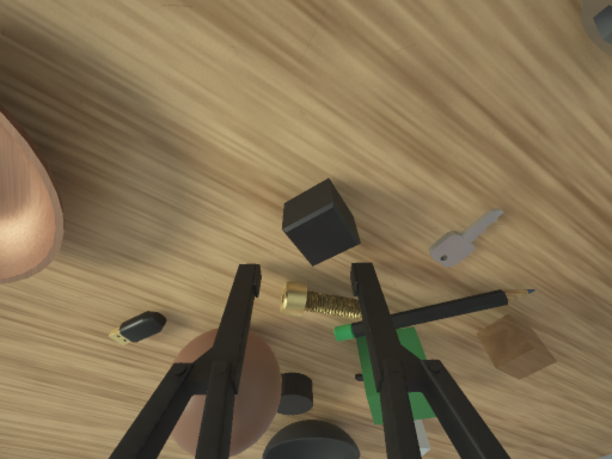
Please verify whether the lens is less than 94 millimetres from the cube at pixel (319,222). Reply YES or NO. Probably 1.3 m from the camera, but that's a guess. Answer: NO.
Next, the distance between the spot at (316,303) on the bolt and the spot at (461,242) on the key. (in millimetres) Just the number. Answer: 84
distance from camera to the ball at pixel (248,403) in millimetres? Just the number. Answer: 147
